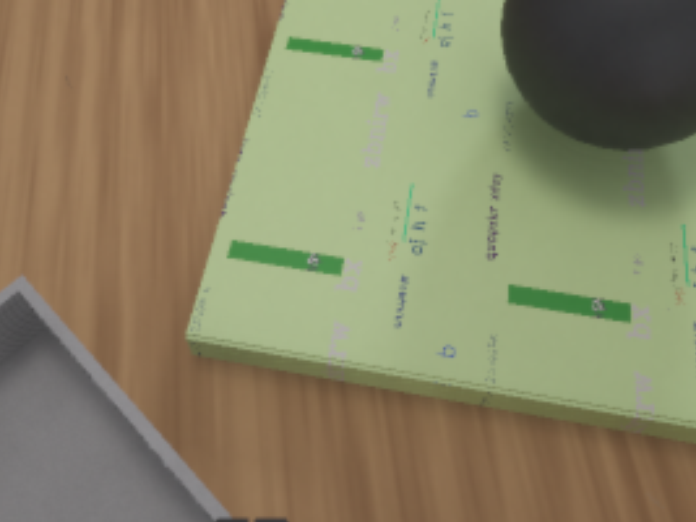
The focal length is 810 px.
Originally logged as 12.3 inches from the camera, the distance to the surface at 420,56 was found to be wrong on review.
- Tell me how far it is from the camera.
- about 9.5 inches
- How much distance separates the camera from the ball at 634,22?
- about 6.9 inches
